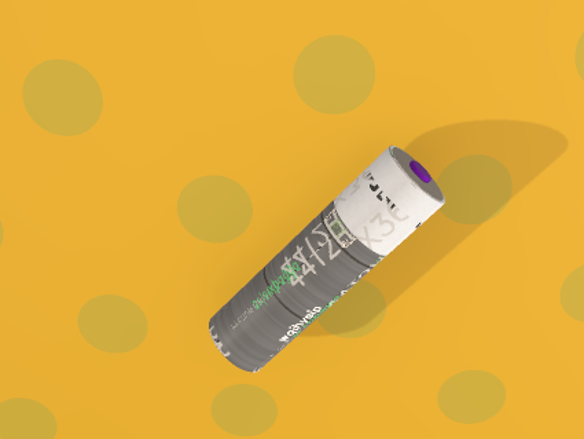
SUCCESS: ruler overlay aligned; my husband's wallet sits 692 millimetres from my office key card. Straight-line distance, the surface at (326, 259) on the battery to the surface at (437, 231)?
Around 33 millimetres.
